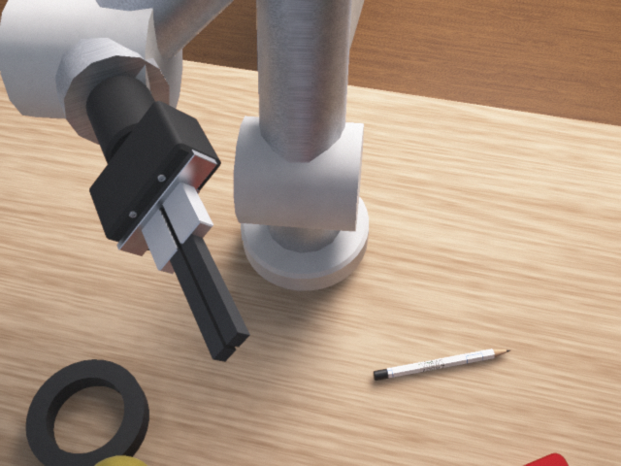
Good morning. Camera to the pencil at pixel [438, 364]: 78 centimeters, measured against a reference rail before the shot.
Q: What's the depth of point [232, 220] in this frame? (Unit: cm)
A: 90 centimeters
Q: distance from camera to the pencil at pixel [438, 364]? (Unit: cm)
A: 78 centimeters
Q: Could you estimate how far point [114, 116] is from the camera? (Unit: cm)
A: 55 centimeters
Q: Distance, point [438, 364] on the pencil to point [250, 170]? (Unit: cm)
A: 29 centimeters
